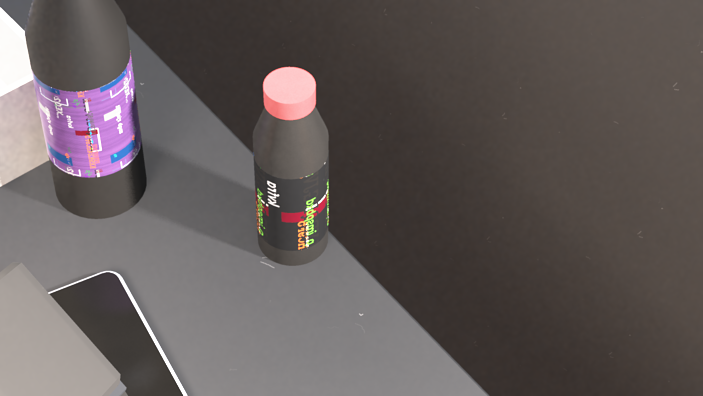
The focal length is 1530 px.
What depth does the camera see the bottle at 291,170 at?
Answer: 895 millimeters.
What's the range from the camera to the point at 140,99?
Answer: 1058 millimeters.
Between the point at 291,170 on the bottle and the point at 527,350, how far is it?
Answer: 600 millimeters.
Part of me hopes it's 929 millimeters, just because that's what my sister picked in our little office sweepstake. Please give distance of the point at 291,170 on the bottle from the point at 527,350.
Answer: 600 millimeters.
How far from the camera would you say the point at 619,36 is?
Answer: 1101 millimeters.
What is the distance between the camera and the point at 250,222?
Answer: 986 millimeters.
